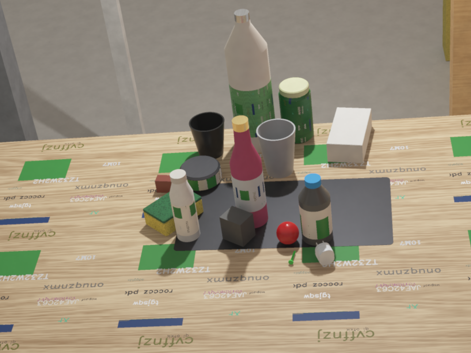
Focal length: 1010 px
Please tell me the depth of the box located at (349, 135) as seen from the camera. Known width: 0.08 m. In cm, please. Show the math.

Actual size ≈ 8.0 cm (given)
Edge pixels: (329, 134), (369, 136)
Apparent size = √((369 - 329)² + (136 - 134)²) = 40 px
Depth = focal length · actual size / apparent size = 1010 · 8.0 / 40 = 202.0 cm
